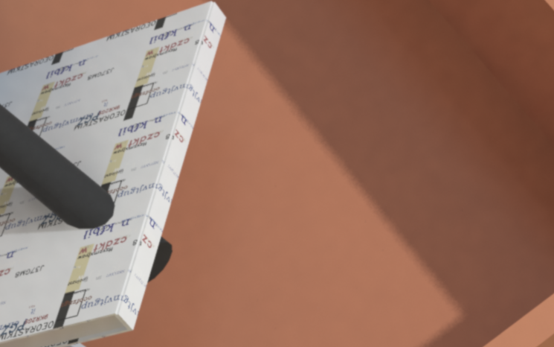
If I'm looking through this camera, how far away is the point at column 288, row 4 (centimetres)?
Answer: 89.7 centimetres
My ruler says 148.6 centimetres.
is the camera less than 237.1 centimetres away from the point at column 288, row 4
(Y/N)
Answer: Y
